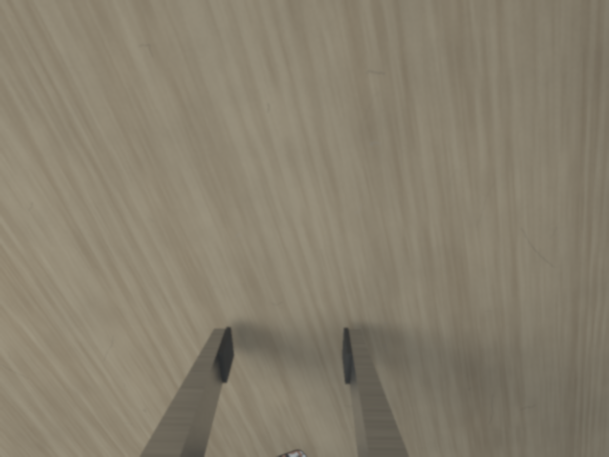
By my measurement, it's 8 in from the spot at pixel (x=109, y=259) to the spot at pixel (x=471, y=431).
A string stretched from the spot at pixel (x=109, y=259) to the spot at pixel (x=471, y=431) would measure 8 in.
